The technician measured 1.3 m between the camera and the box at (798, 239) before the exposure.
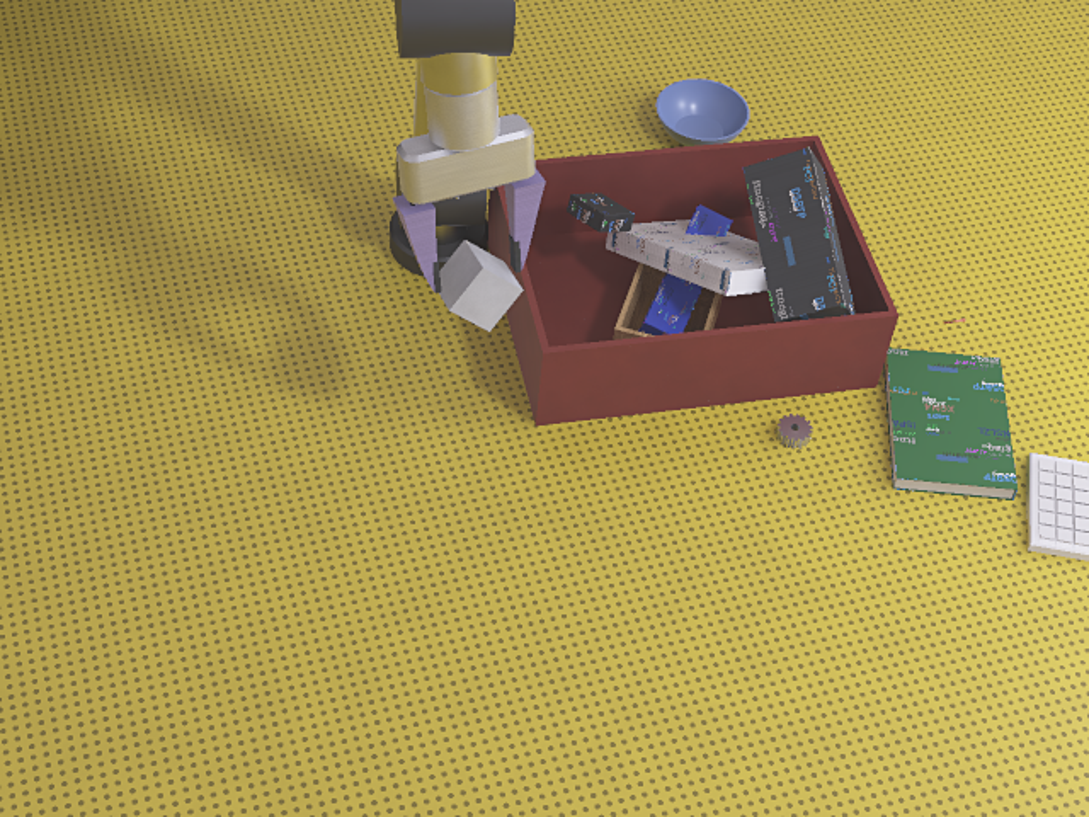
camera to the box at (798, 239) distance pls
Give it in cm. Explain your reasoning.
Distance from the camera = 130.0 cm (as stated)
There's nothing to calculate: the depth is 130.0 cm.
